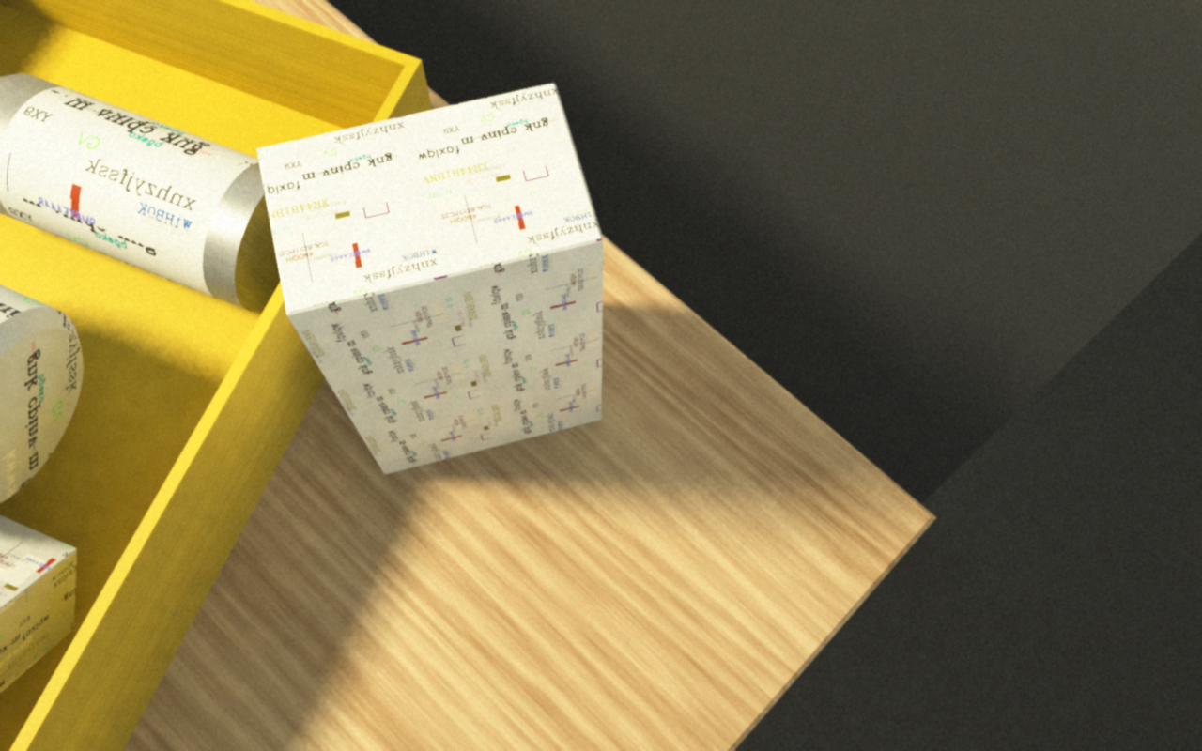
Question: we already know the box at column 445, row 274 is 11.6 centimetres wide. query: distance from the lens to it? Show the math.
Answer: True size = 11.6 cm (given)
Edge pixels: (289, 318), (602, 248)
Apparent size = √((602 − 289)² + (318 − 248)²) = 321 px
Focal length ≈ 1110 px
Distance from the camera = focal length × true size / apparent size = 1110 × 11.6 / 321 = 40.1 cm
